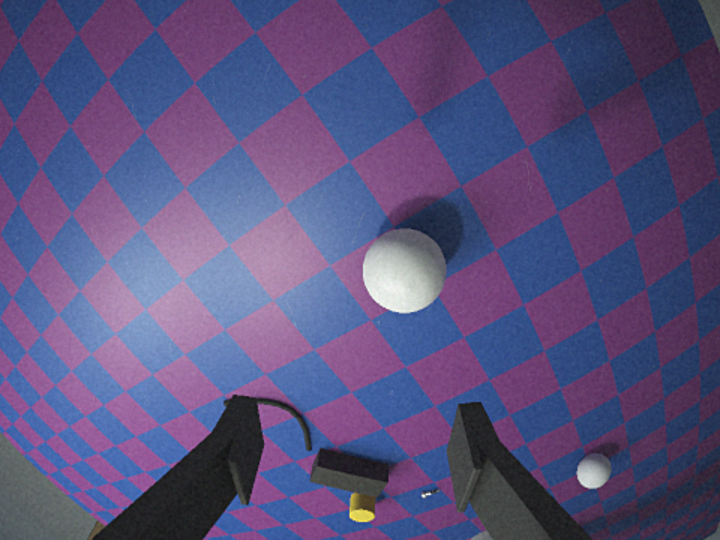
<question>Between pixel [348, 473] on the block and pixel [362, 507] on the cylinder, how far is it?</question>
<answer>Around 0.065 metres.</answer>
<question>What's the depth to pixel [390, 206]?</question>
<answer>Around 0.26 metres.</answer>
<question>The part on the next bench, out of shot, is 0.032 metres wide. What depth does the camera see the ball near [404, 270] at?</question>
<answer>Around 0.223 metres.</answer>
